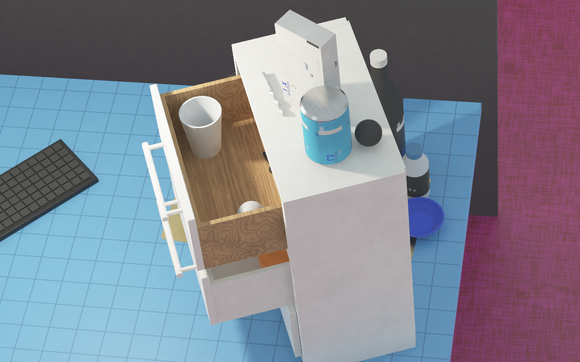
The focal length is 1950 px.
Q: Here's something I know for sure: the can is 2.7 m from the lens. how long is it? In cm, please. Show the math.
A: Distance from the camera ≈ 270.0 cm (your figure)
Edges: (322, 85), (331, 164)
Apparent span = sqrt((331 - 322)^2 + (164 - 85)^2) = 80 px
Actual span = distance from the camera * apparent span / focal length = 270.0 * 80 / 1950 = 11.1 cm
